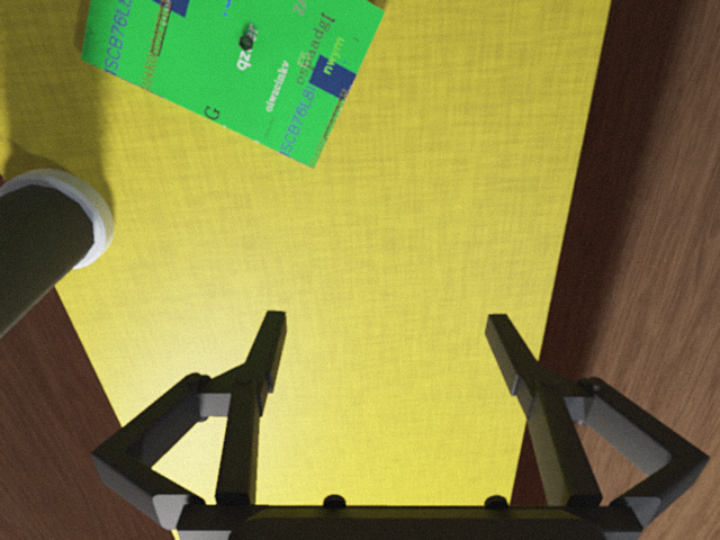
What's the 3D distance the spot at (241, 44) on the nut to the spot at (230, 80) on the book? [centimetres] 2.8 centimeters
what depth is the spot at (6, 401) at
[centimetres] 70.4 centimeters
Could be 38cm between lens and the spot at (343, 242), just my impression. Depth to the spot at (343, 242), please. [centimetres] 41.4 centimeters
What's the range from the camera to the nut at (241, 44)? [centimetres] 31.4 centimeters
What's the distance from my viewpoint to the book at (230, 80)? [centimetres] 32.9 centimeters
